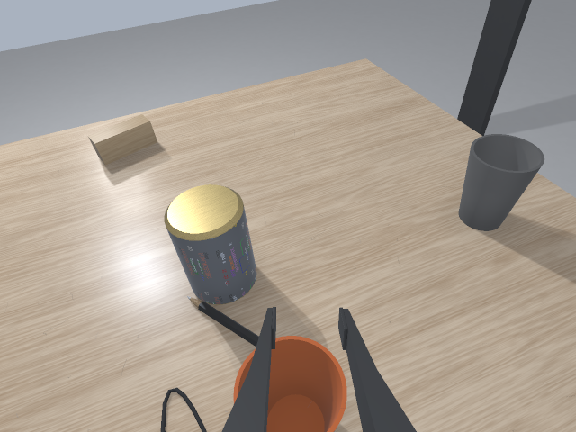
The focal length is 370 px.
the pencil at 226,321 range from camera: 37.1 centimetres.
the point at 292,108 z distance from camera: 69.1 centimetres.
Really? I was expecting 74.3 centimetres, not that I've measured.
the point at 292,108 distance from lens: 69.1 centimetres.
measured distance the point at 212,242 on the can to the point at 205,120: 41.4 centimetres.
